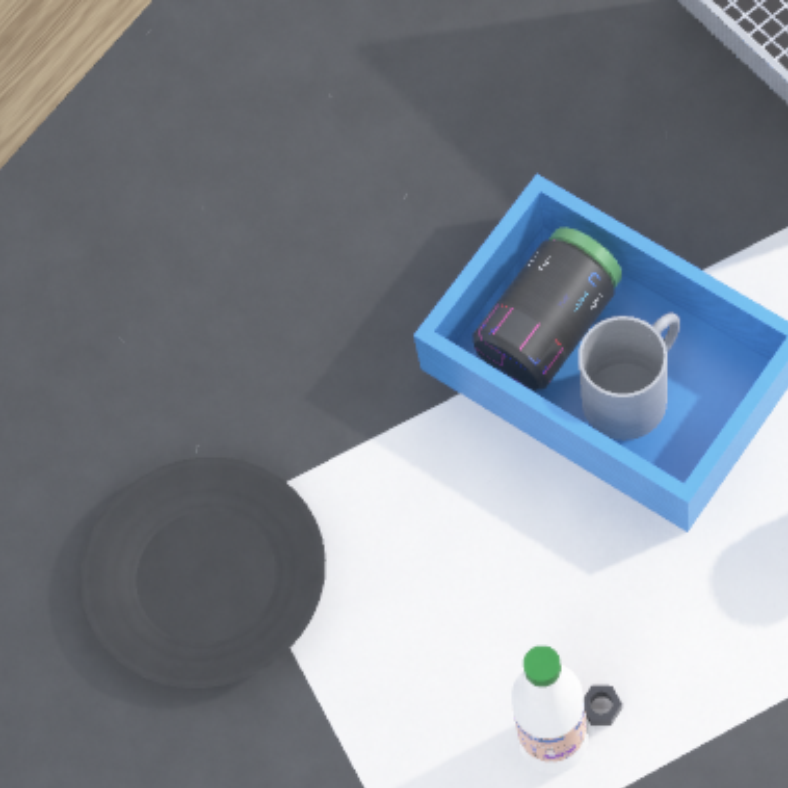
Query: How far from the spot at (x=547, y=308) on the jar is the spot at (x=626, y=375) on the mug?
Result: 11 cm
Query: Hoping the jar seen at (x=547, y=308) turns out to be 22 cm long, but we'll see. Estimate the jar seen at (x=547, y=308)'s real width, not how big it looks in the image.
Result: 8 cm
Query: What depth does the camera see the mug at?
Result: 226 cm
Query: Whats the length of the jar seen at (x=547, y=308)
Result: 15 cm
